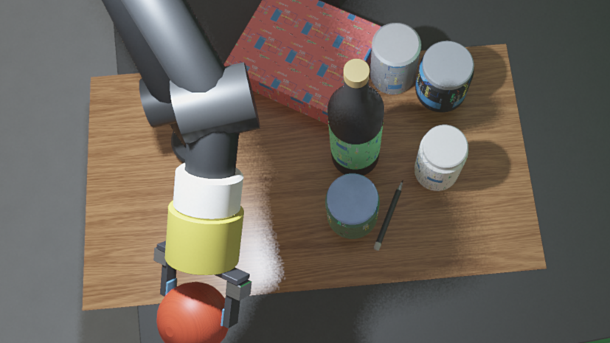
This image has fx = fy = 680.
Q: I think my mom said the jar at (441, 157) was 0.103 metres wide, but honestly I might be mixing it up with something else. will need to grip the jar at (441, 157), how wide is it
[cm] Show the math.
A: Depth ≈ 96.2 cm
Edges: (420, 147), (461, 168)
Size in the image = √((461 - 420)² + (168 - 147)²) = 46 px
Actual size = depth × size in the image / focal length = 96.2 × 46 / 680 = 6.5 cm
